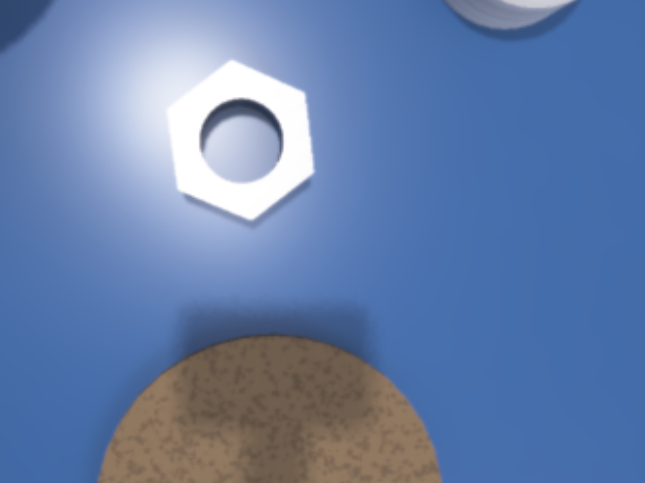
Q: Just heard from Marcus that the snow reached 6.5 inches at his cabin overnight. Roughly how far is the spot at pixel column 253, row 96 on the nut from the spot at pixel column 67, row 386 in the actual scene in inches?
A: 3.5 inches
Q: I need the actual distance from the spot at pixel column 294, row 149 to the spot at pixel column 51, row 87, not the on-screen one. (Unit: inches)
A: 2.5 inches
